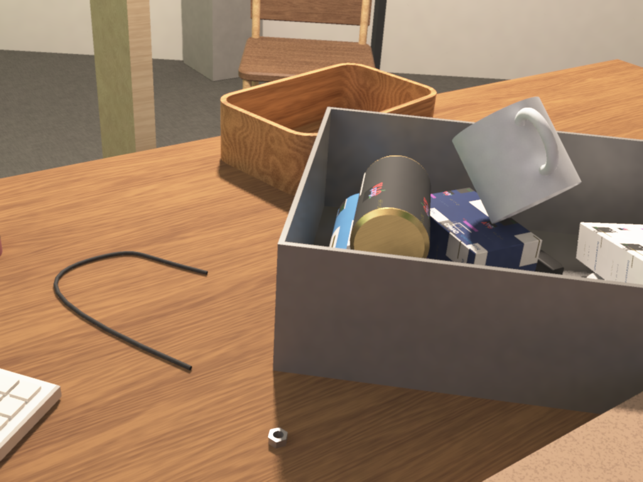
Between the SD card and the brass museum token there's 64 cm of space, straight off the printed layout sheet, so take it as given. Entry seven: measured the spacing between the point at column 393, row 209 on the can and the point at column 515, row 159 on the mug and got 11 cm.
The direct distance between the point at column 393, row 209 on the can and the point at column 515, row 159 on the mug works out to 11 cm.
